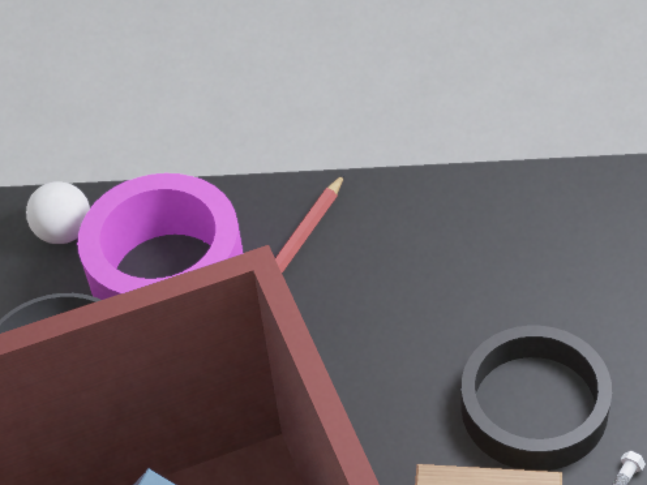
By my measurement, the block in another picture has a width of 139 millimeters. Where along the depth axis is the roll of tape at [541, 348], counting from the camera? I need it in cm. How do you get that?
True size ≈ 9.1 cm
Endpoints: (462, 398), (611, 398)
Size in pixels = 611 - 462 = 149 px
Focal length ≈ 1460 px
Depth = focal length × true size / size in pixels = 1460 × 9.1 / 149 = 89.2 cm
